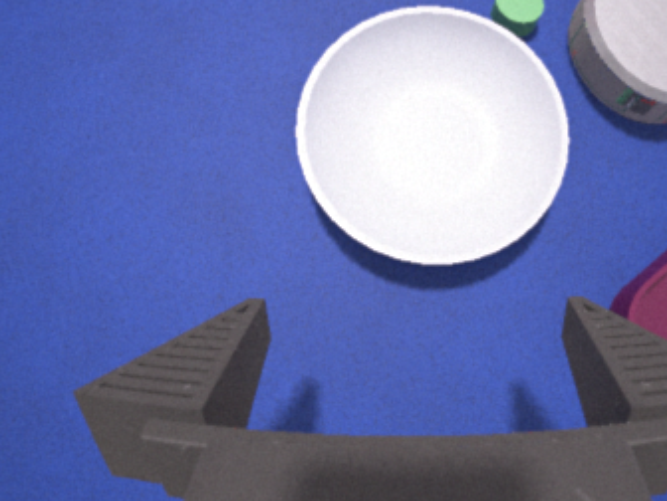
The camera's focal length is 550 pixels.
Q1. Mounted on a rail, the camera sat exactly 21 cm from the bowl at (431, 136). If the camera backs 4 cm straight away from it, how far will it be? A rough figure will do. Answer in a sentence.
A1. That comes to 25 cm.

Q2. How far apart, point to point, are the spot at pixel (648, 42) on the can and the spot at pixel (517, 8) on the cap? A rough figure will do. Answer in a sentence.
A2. I get 6 cm.

